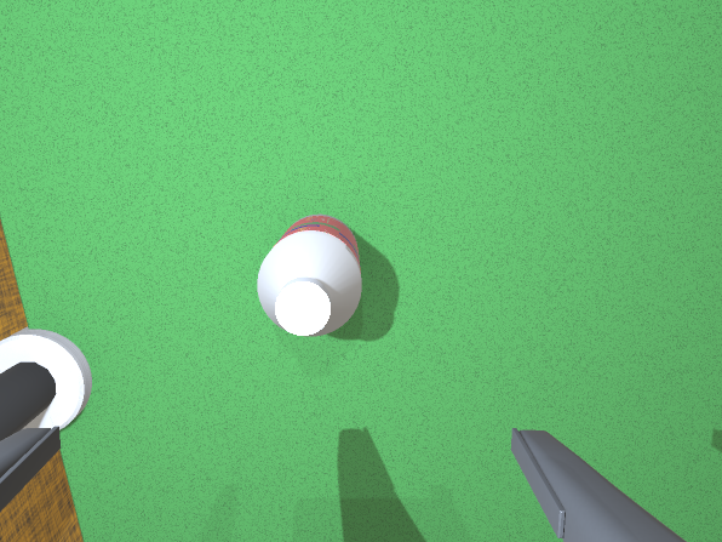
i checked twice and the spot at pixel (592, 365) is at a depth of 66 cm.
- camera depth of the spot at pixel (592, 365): 66 cm
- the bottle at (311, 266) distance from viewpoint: 44 cm
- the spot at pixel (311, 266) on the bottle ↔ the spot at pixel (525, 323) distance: 30 cm
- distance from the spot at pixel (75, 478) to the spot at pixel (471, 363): 43 cm
